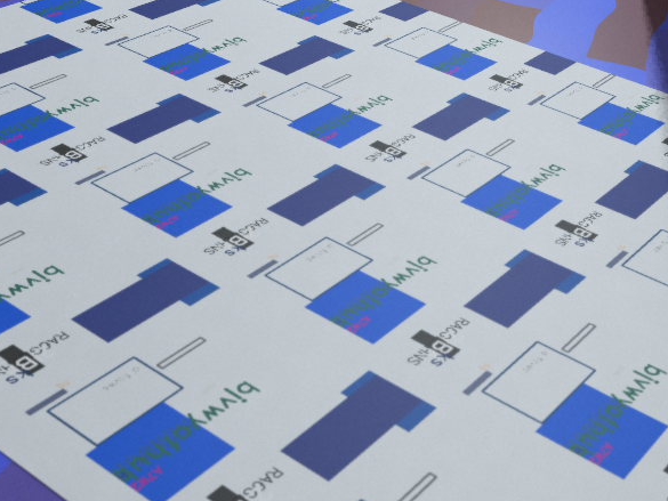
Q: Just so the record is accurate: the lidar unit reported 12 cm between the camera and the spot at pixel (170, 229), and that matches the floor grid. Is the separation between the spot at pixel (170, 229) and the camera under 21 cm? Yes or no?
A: yes
